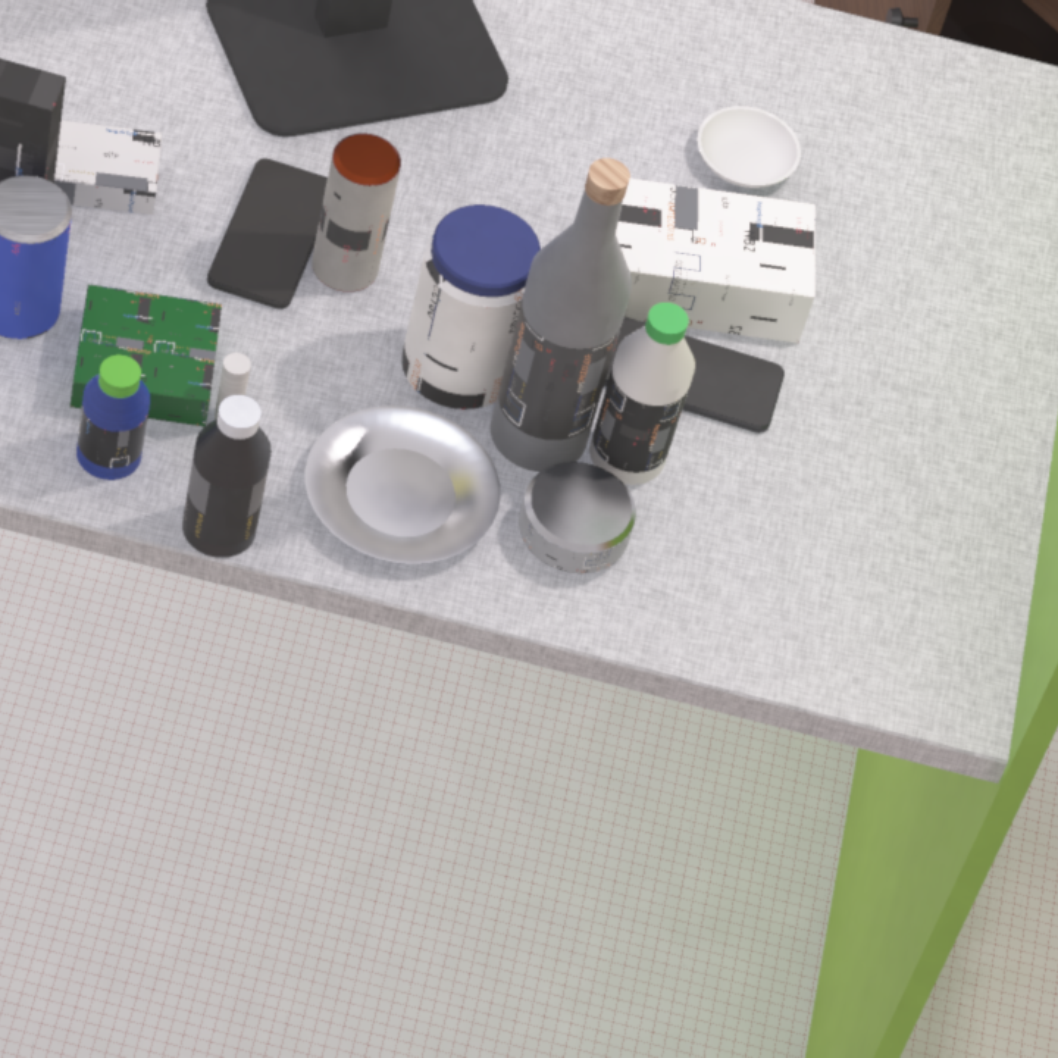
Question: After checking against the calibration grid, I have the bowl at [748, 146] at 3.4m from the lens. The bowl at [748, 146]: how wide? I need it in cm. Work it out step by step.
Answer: Depth: about 340.0 cm (given)
Edge pixels: (700, 146), (800, 146)
Size in the image = 800 - 700 = 100 px
Focal length: about 4150 px
Physical size = depth * size in the image / focal length = 340.0 * 100 / 4150 = 8.2 cm
